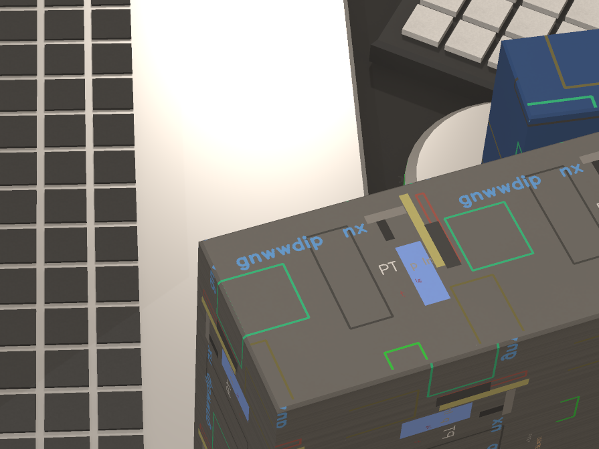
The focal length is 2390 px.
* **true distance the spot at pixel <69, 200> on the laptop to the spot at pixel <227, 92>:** 3.3 inches.
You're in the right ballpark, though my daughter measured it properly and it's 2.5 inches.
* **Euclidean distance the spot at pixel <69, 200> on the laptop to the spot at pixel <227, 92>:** 2.5 inches.
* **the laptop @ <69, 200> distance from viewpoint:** 27.5 inches.
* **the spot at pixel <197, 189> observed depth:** 27.7 inches.
